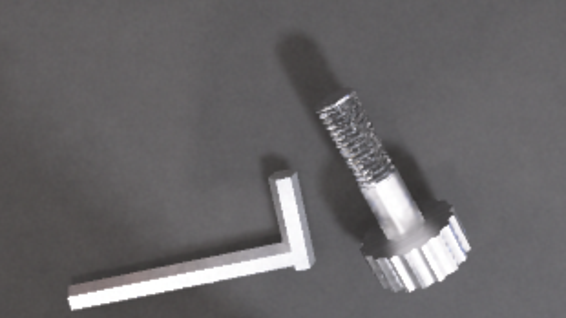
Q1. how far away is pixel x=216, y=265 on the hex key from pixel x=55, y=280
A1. About 3.5 cm.

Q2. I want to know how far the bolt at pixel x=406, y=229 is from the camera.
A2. About 13.8 cm.

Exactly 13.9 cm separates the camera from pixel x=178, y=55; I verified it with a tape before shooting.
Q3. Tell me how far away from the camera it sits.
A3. 13.9 cm.

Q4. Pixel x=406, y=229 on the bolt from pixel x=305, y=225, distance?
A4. About 2.1 cm.

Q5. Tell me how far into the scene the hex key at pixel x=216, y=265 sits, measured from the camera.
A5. About 14.8 cm.

